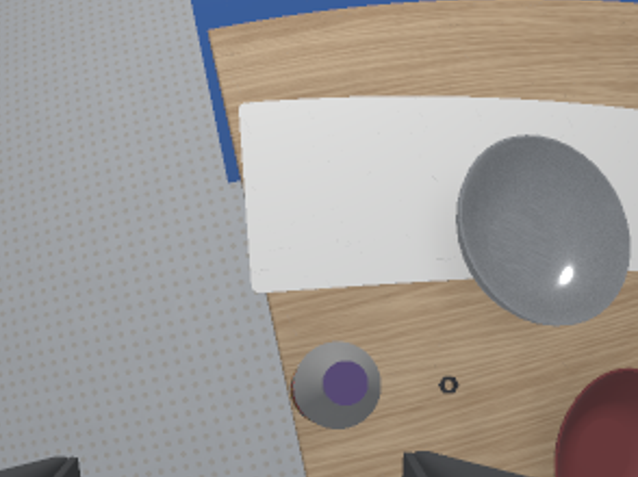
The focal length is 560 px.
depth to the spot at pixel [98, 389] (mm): 1335
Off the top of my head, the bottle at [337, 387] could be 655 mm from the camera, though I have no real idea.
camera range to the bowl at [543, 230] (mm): 564
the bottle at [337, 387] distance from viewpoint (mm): 358
